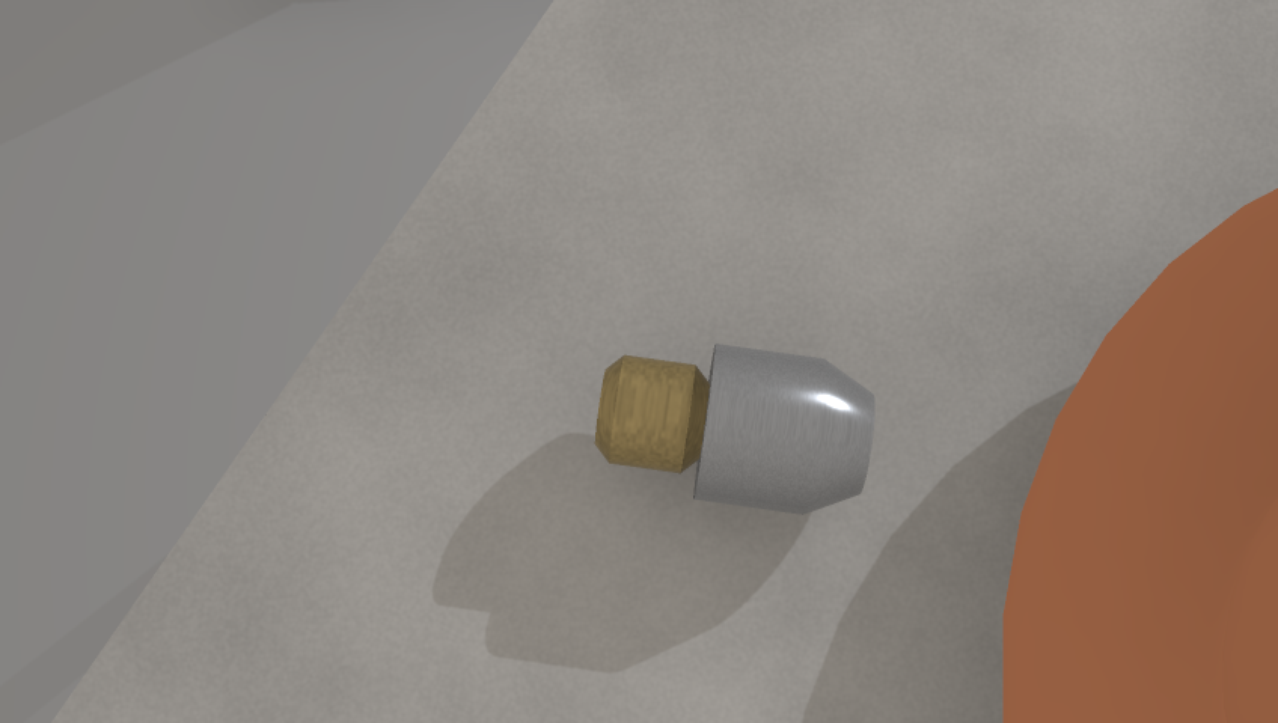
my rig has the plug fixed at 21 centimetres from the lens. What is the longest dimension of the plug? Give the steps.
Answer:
Distance = 21.0 cm, as given
Edge pixels: (598, 406), (872, 444)
Size in the image = √((872 - 598)² + (444 - 406)²) = 277 px
Focal length ≈ 1610 px
Real size = distance · size in the image / focal length = 21.0 · 277 / 1610 = 3.6 cm
